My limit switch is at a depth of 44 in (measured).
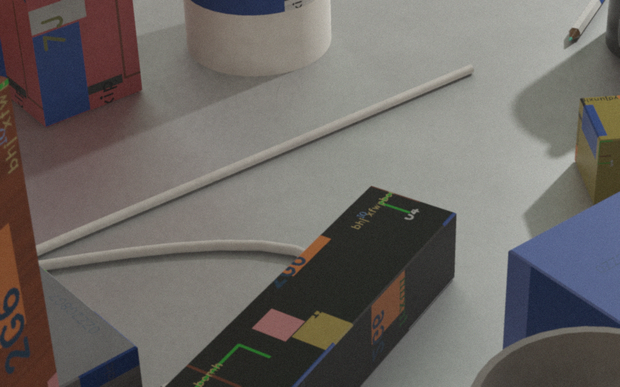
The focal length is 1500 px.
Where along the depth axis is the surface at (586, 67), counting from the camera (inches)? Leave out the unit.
34.5
